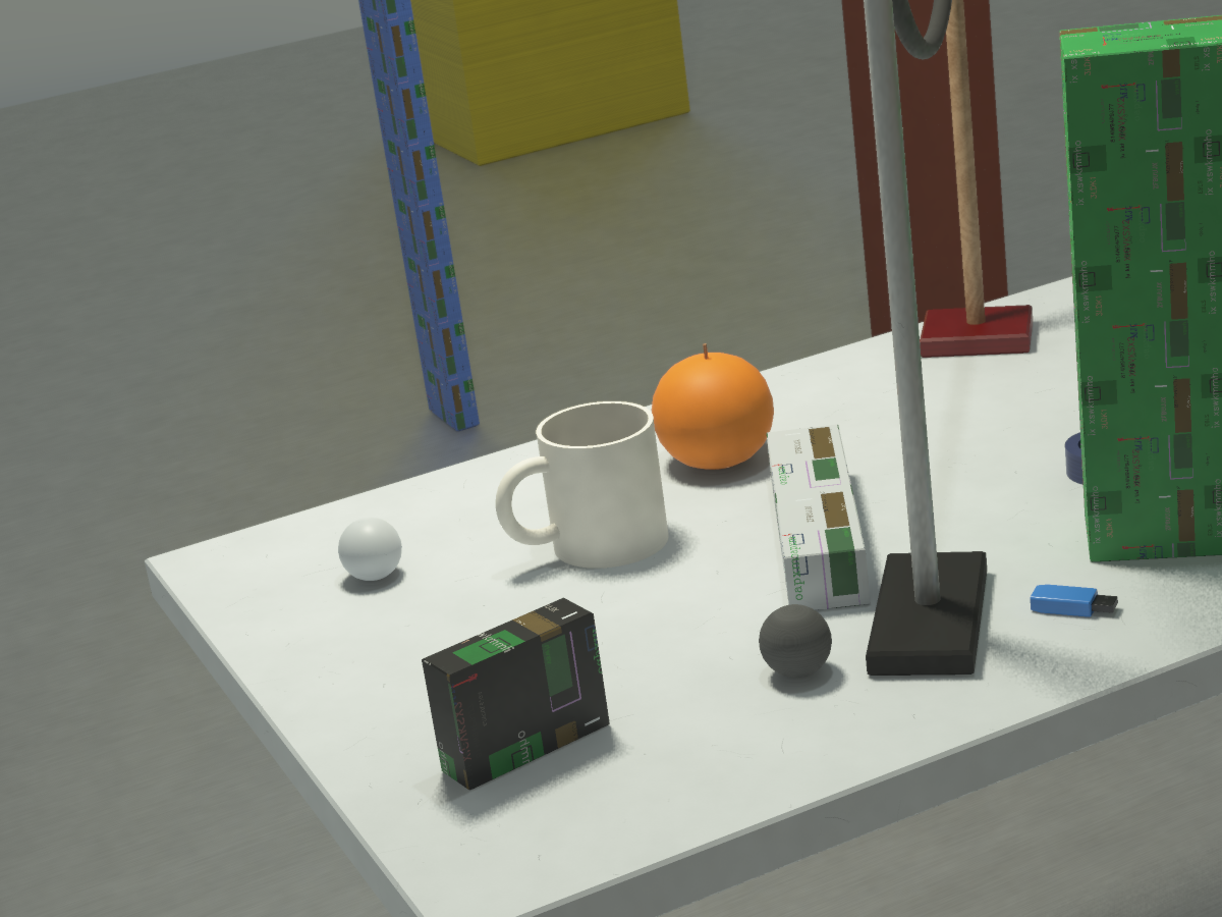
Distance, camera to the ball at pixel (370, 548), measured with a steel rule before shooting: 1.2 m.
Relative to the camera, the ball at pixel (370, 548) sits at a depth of 1.2 m.
